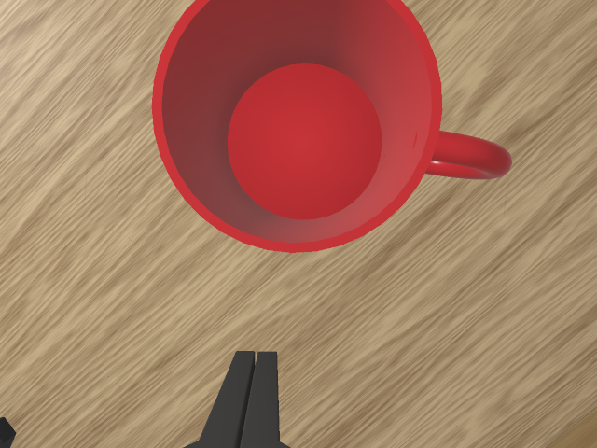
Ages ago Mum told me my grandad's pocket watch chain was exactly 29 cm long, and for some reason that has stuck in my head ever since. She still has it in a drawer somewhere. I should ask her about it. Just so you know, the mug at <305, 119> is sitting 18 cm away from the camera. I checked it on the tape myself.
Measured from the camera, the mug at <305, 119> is 18 cm away.
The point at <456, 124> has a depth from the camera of 18 cm.
